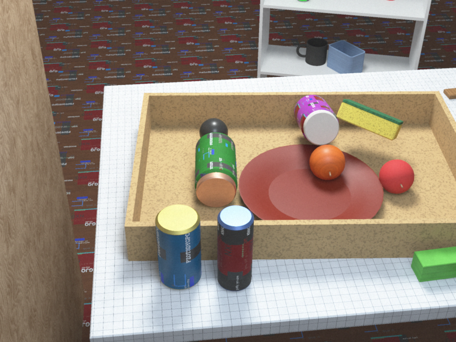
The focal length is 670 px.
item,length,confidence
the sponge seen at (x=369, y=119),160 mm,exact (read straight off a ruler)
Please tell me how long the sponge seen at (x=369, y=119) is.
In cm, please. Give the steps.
True size ≈ 16.0 cm, as given
Answer: 16.0 cm
